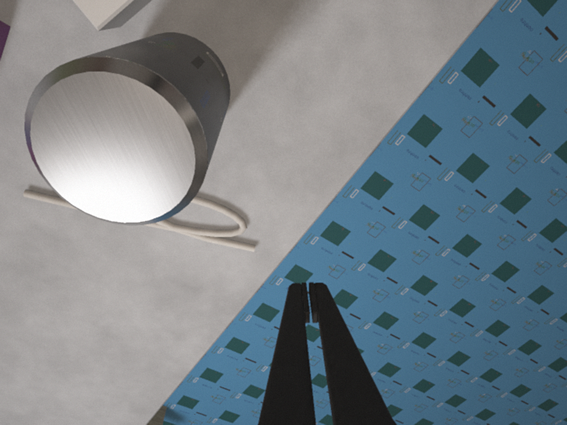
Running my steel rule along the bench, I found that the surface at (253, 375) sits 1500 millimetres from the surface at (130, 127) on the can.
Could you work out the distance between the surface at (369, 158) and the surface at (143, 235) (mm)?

853

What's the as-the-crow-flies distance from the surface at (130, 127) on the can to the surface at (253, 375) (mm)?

1500

